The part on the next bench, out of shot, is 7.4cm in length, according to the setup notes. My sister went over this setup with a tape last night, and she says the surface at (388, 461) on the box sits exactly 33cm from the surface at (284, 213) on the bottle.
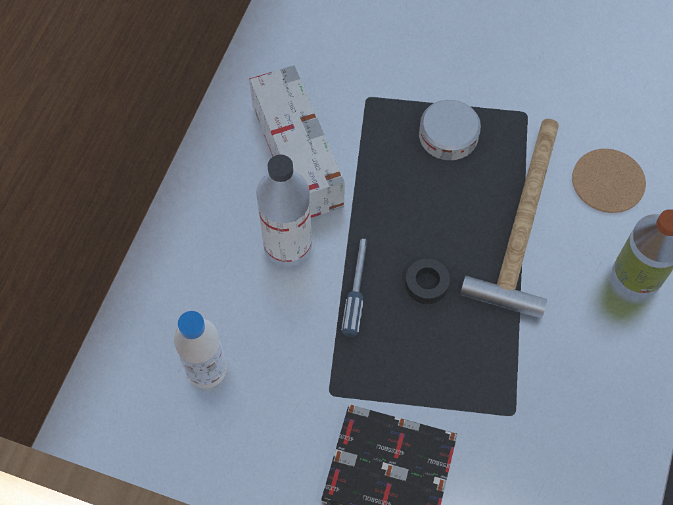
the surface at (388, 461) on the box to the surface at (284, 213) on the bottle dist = 33cm
